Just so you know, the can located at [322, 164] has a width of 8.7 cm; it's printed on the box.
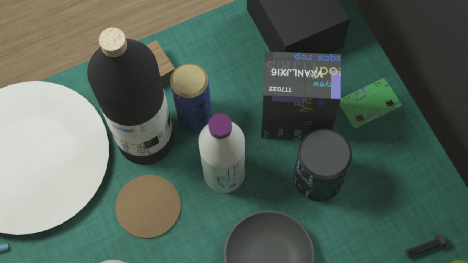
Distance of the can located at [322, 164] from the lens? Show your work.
True span = 8.7 cm (your figure)
Edges: (296, 159), (347, 170)
Apparent span = √((347 - 296)² + (170 - 159)²) = 52 px
Focal length ≈ 750 px
Distance = focal length · true span / apparent span = 750 · 8.7 / 52 = 125.5 cm
